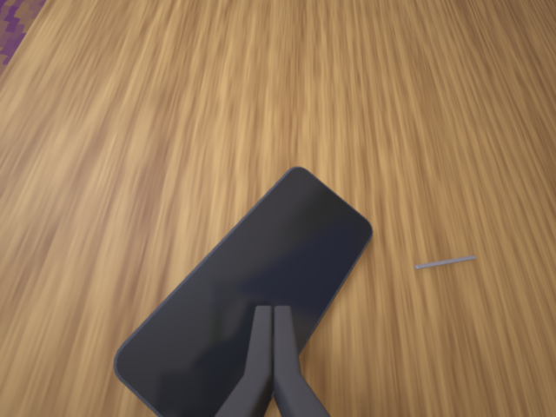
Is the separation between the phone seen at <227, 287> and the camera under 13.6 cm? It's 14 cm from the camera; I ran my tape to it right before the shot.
no
